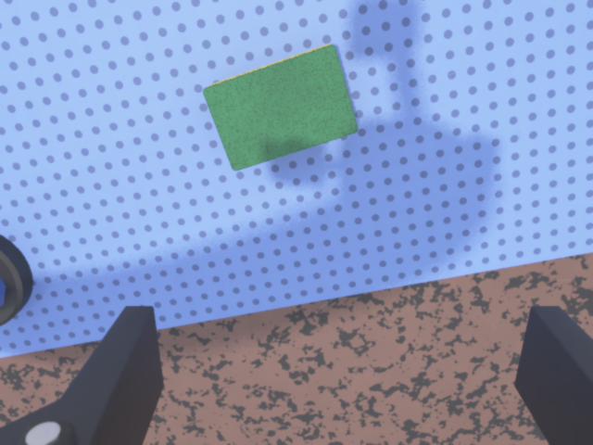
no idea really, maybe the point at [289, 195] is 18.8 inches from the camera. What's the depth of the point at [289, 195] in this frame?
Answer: In camera coordinates, the point at [289, 195] has a depth of 15.6 inches.
